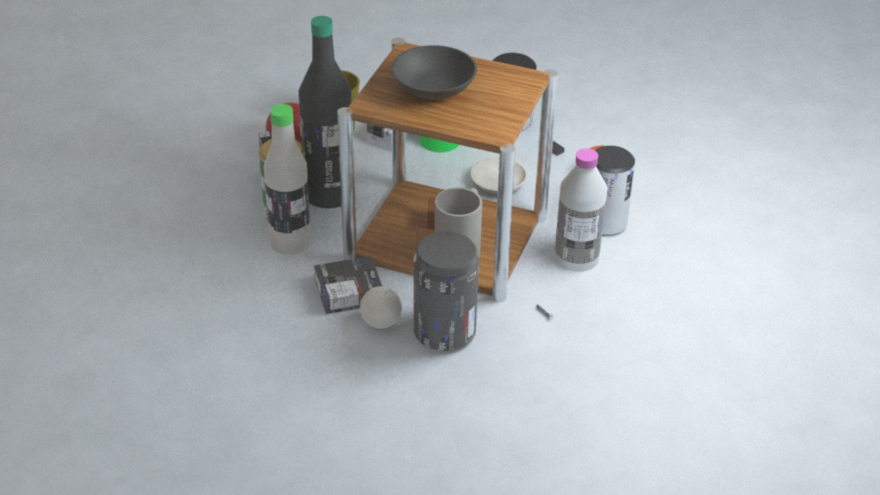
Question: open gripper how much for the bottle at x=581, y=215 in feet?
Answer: 0.2 ft.

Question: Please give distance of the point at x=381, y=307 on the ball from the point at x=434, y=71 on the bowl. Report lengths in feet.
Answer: 1.1 ft.

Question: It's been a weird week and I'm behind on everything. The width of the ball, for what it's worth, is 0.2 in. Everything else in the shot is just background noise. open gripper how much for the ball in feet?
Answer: It looks closer to 0.2 ft, so I'd double-check that 0.2 in.

